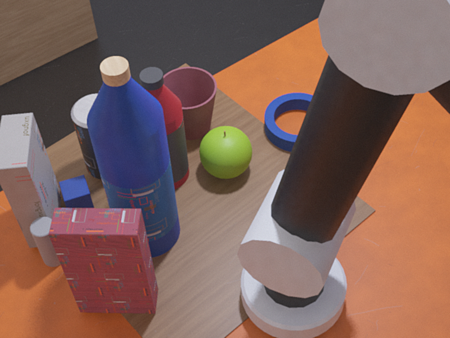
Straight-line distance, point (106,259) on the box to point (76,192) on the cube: 0.207 m.
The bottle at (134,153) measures 0.084 m across.
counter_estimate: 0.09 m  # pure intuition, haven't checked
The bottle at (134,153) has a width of 0.084 m.
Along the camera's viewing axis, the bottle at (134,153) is 0.786 m out.
